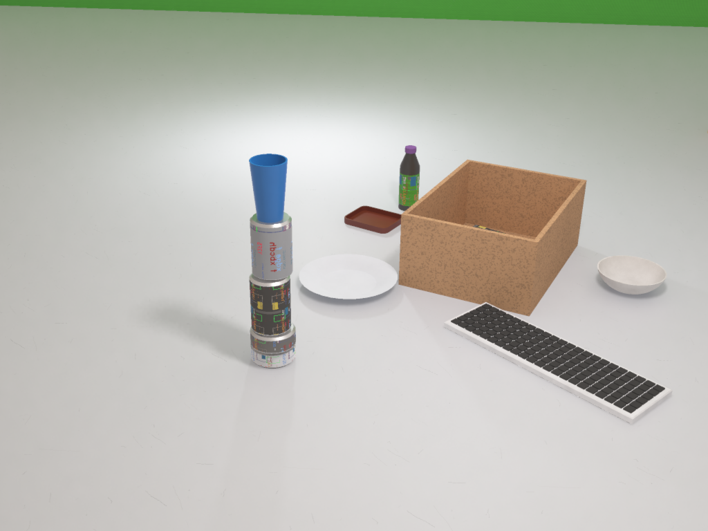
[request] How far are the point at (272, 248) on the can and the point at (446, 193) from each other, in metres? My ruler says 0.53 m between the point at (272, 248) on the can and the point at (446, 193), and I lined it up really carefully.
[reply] 0.53 meters
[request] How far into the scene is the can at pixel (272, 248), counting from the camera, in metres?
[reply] About 1.21 meters
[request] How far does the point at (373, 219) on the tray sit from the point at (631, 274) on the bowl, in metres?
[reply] About 0.52 meters
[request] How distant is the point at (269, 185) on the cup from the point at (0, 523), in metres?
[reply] About 0.53 meters
